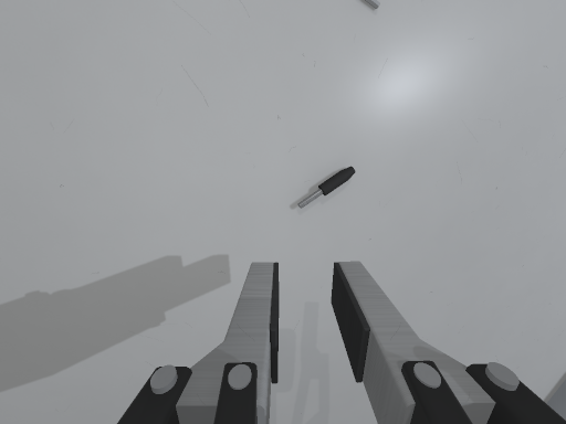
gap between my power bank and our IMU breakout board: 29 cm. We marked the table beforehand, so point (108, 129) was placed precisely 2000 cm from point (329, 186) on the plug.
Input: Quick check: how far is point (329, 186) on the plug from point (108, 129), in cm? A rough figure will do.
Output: It looks closer to 12 cm, so I'd double-check that 2000 cm.
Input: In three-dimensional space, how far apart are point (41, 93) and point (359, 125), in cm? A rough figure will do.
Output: 16 cm
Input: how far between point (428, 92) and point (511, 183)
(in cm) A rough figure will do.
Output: 12 cm
